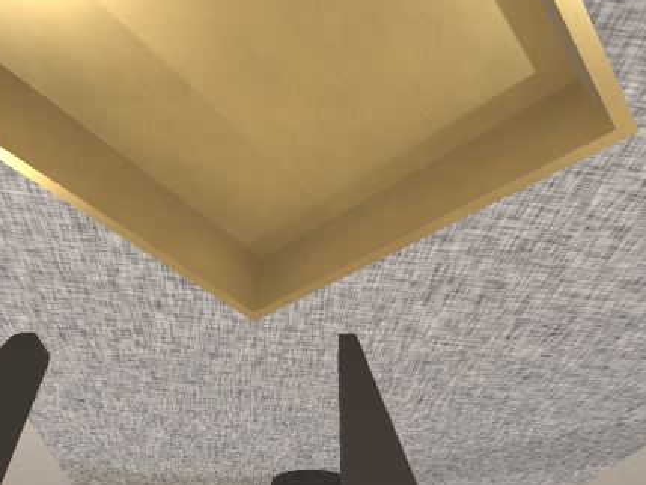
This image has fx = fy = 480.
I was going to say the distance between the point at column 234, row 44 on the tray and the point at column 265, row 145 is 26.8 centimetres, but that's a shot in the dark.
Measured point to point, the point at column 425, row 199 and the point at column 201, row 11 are 11.4 centimetres apart.
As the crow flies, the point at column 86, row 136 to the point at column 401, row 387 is 28.4 centimetres.
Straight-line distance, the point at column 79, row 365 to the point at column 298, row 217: 23.1 centimetres.
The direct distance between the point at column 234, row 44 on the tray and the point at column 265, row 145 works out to 4.6 centimetres.
